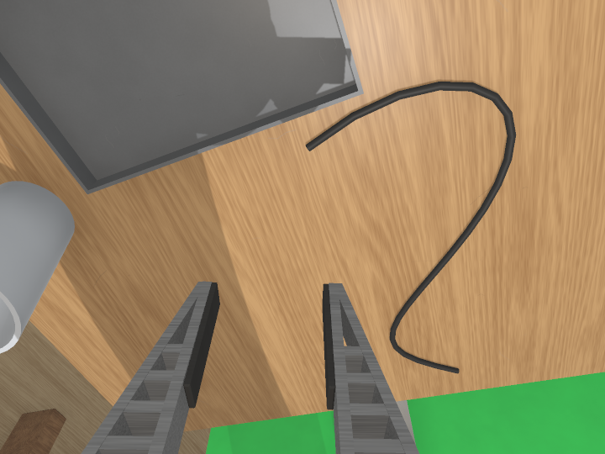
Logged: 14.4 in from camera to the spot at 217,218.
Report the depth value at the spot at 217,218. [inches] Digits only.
14.4

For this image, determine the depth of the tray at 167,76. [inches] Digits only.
11.5

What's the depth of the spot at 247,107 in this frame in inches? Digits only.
11.9

